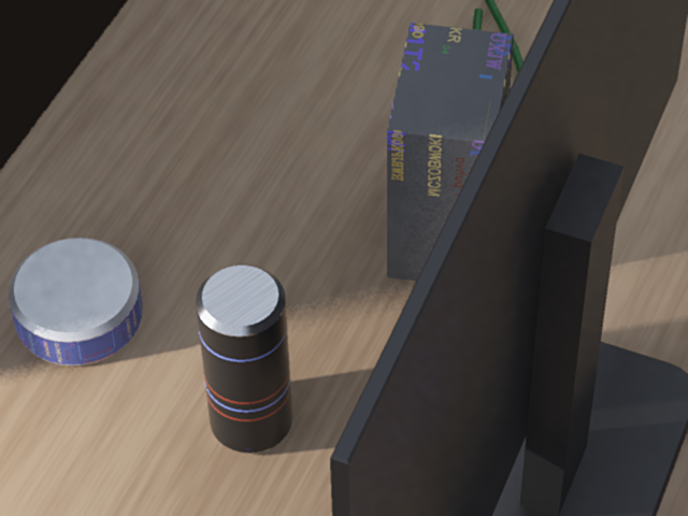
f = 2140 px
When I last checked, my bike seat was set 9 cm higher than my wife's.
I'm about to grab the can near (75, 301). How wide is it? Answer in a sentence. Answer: The width of the can near (75, 301) is 8 cm.
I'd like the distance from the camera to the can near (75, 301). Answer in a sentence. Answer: Measured from the camera, the can near (75, 301) is 139 cm away.
